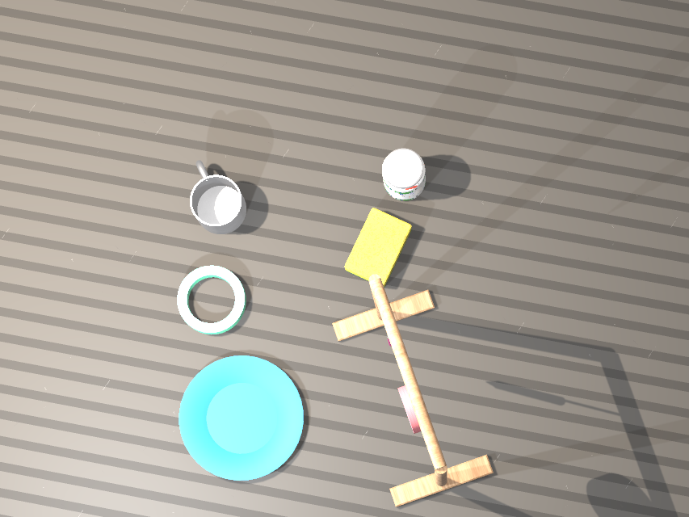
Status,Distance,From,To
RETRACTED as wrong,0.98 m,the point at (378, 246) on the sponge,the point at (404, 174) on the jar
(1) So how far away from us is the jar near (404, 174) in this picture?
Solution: Depth: 3.31 m.
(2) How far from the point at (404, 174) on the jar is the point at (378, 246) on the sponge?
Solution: About 0.13 m, straight-line.
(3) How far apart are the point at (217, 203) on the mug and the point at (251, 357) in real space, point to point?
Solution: 0.25 m
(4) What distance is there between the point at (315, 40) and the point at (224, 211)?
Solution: Straight line: 0.31 m.
